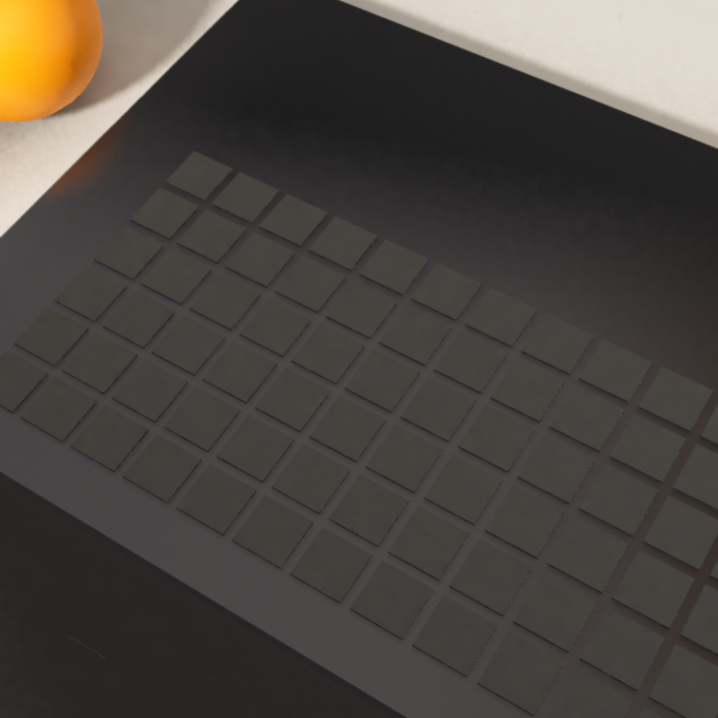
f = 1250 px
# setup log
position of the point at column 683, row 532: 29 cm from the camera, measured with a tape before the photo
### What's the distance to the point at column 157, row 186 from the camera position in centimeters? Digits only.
35.7

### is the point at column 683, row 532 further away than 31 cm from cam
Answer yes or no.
no

